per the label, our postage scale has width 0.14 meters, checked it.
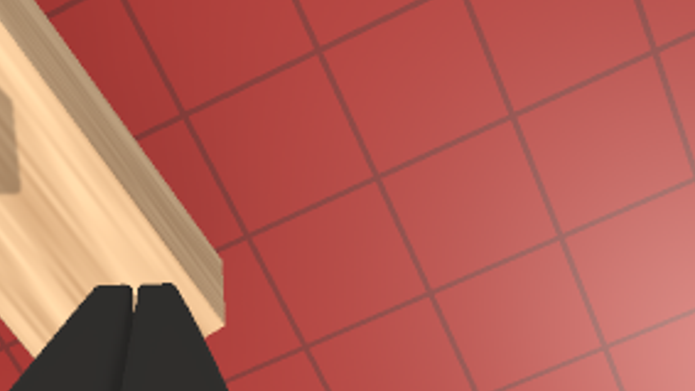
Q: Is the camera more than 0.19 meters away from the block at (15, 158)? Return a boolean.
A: False
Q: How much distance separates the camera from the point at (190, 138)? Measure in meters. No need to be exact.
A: 0.19
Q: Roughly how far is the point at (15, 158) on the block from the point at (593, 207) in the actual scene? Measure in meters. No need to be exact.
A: 0.12
